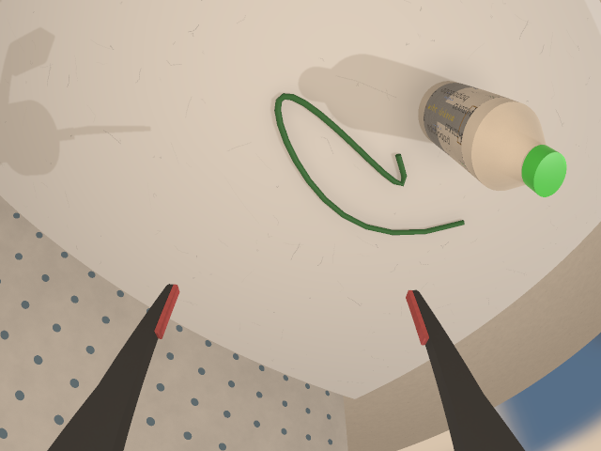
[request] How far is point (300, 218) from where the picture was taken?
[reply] 33.1cm
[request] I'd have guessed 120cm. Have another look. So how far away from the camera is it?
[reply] 33.1cm
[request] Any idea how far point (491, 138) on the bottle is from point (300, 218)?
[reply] 21.5cm
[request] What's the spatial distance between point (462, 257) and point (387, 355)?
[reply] 23.1cm
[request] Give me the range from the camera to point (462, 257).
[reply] 36.4cm
